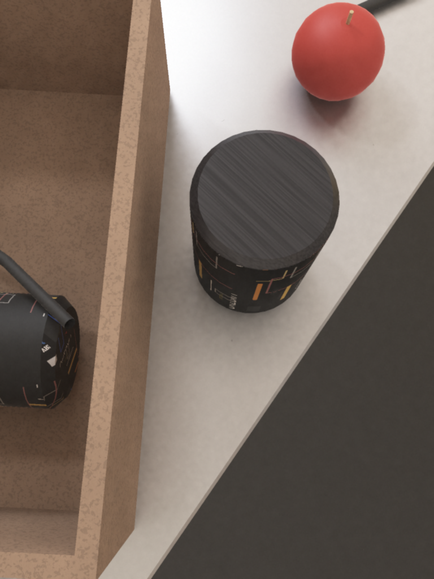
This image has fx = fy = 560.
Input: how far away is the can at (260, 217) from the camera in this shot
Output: about 0.267 m
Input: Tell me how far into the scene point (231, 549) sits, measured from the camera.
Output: about 1.109 m
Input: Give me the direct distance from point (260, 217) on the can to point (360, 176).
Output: about 0.157 m
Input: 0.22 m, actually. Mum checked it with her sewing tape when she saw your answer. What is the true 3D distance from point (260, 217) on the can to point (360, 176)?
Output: 0.22 m
